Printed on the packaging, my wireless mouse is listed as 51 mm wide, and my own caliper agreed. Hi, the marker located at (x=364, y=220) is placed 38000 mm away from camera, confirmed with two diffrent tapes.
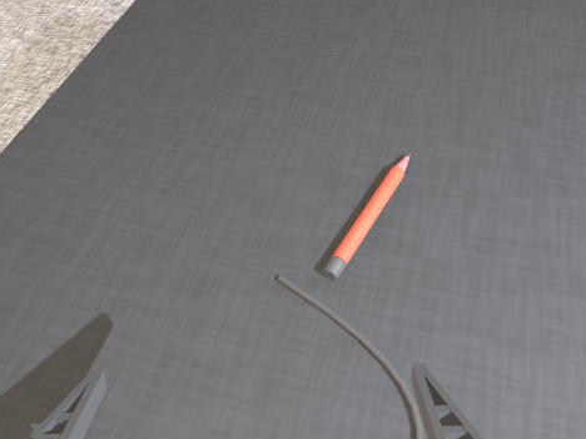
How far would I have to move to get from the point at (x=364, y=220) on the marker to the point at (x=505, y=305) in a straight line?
That's roughly 110 mm.
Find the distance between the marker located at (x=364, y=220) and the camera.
38000 mm can't be right. It looks like about 394 mm.
